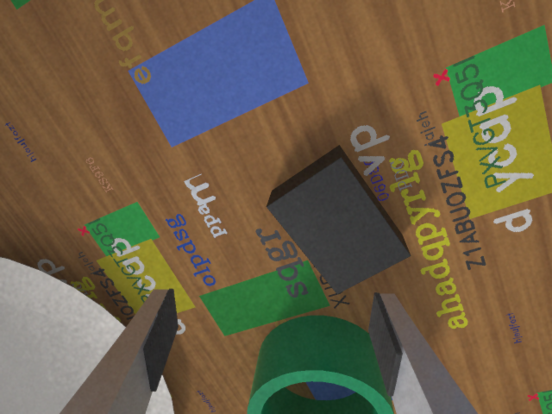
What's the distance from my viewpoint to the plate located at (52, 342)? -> 29.8 cm
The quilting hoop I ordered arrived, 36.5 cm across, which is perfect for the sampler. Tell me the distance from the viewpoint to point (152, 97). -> 21.1 cm
